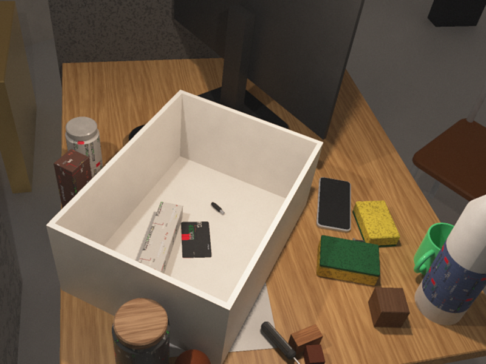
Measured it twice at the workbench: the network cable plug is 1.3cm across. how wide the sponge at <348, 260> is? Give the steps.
Distance ≈ 99.2 cm
Opposite edges: (345, 279), (352, 240)
Size in pixels = √((352 − 345)² + (279 − 240)²) = 40 px
Focal length ≈ 540 px
Real size = distance × size in pixels / focal length = 99.2 × 40 / 540 = 7.3 cm
